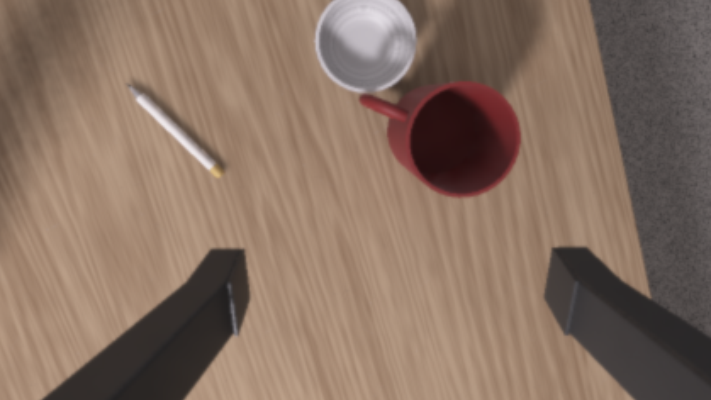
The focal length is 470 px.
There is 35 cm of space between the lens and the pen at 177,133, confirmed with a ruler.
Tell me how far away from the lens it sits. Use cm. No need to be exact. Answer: 35
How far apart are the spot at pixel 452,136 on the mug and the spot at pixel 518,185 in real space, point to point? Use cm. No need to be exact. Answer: 7
